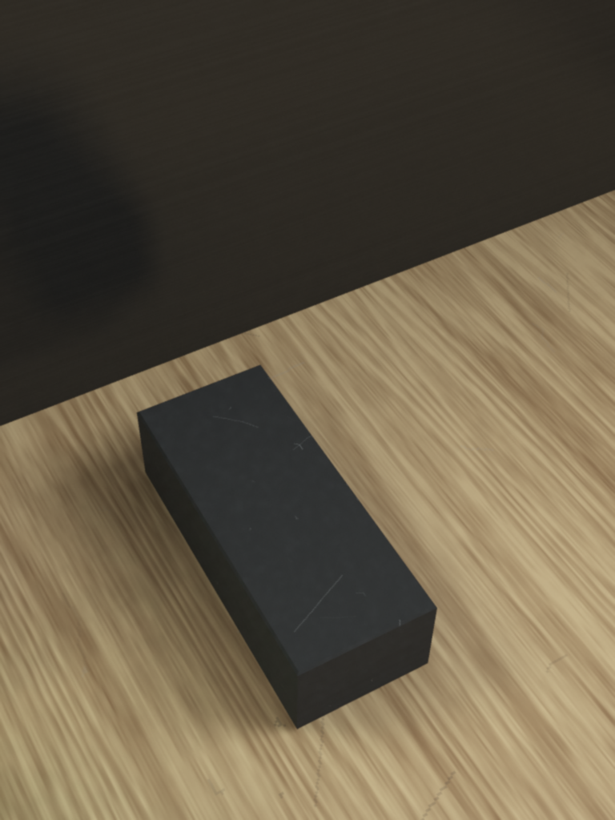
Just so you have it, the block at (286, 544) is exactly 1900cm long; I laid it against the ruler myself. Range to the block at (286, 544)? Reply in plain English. Roughly 30.2cm from the viewpoint.
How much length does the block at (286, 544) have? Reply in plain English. 1900cm can't be right. It looks like about 9.7cm.
